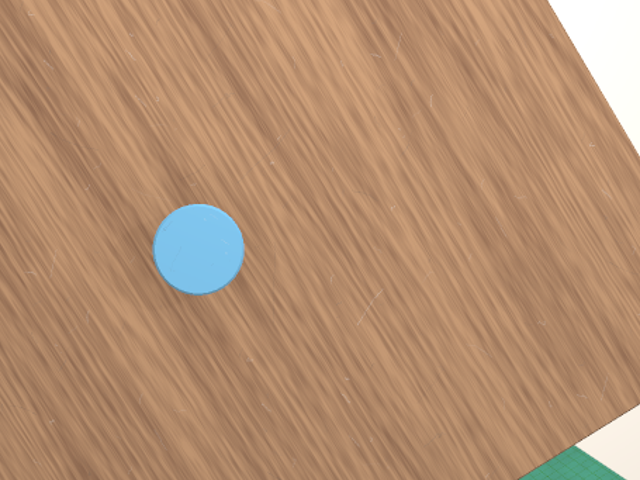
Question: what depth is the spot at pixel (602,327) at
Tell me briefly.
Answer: The camera is 410 mm from the spot at pixel (602,327).

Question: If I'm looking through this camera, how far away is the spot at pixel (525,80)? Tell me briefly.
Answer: Approximately 392 mm.

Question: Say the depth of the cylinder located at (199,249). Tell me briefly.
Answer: 337 mm from the camera.

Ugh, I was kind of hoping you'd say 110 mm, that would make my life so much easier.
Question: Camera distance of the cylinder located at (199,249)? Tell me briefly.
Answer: Around 337 mm.

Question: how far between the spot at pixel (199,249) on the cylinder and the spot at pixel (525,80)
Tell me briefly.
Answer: It's about 213 mm.

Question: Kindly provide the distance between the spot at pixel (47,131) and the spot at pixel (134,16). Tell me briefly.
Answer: Approximately 83 mm.

